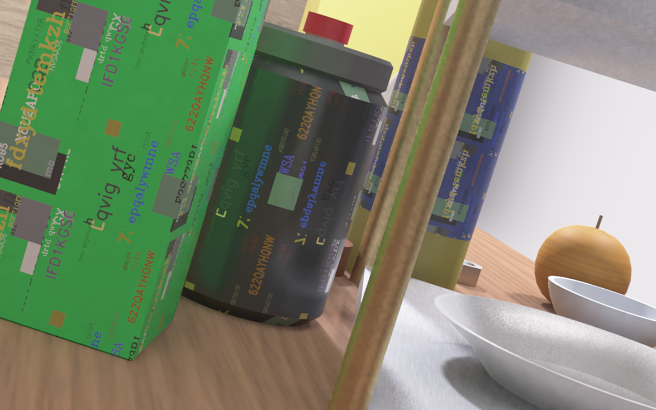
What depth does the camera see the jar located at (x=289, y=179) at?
Around 51 cm

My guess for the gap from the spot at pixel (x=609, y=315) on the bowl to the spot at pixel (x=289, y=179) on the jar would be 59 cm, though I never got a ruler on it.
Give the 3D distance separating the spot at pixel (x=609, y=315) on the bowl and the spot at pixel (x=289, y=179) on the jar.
Around 30 cm

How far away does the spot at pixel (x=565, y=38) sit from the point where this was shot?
Around 51.5 cm

